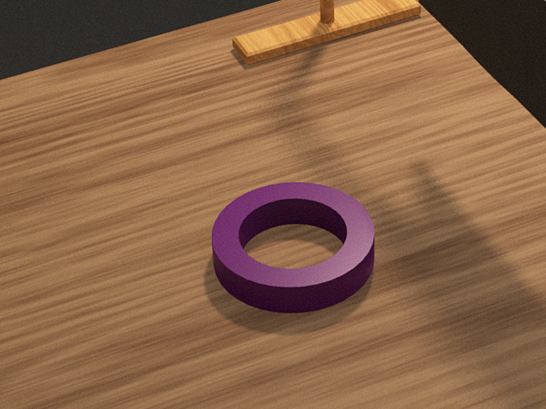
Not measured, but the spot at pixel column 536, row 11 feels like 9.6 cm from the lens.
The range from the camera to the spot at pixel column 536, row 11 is 106.8 cm.
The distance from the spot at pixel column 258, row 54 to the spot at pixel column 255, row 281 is 29.5 cm.
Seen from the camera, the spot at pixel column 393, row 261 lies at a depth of 120.3 cm.
